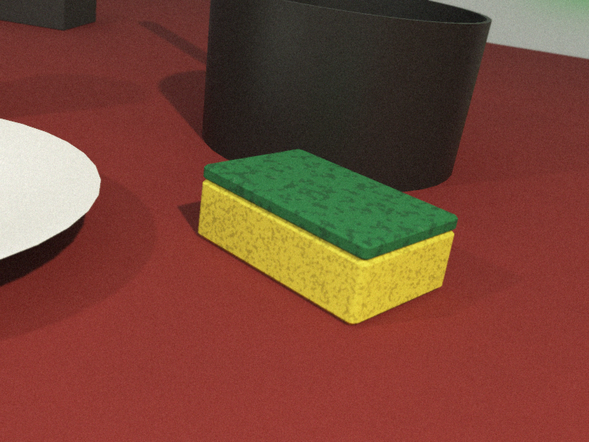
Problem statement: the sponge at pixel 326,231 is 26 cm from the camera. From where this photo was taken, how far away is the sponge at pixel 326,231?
26 cm
